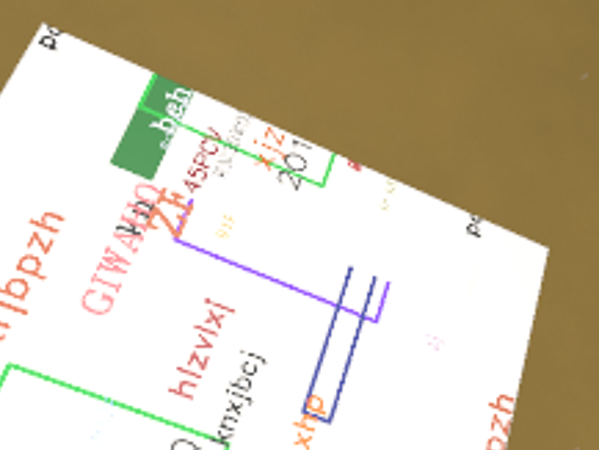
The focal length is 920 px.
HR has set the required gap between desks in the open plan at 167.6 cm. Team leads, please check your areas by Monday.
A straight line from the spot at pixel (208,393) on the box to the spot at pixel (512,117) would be 18.6 cm long.
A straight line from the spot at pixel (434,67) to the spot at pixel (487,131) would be 3.4 cm long.
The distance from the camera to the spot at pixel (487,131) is 36.6 cm.
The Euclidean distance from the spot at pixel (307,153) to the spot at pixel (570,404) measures 13.8 cm.
